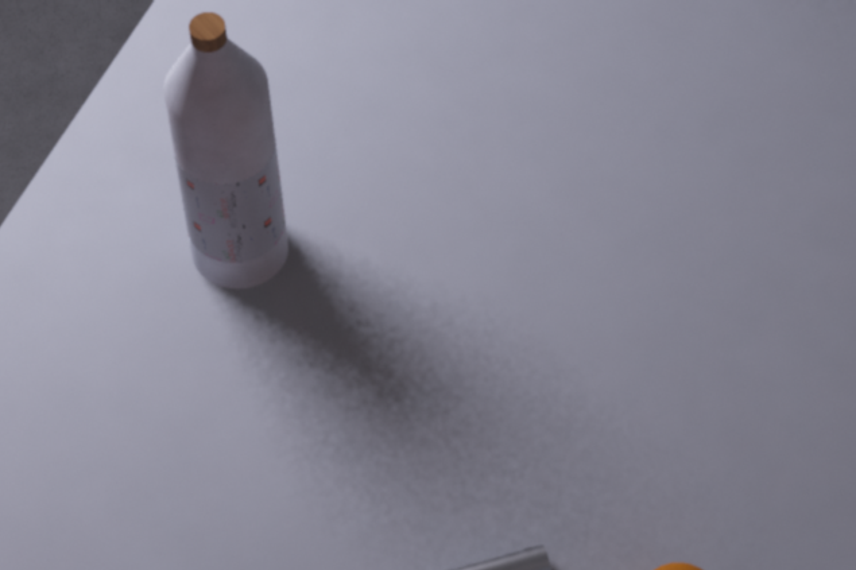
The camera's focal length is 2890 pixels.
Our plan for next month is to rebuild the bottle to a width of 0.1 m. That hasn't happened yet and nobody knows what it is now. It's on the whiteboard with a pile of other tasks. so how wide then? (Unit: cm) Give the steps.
Depth ≈ 246.0 cm
Endpoints: (176, 158), (275, 141)
Size in pixels = sqrt((275 - 176)^2 + (158 - 141)^2) = 100 px
Real size = depth * size in pixels / focal length = 246.0 * 100 / 2890 = 8.5 cm
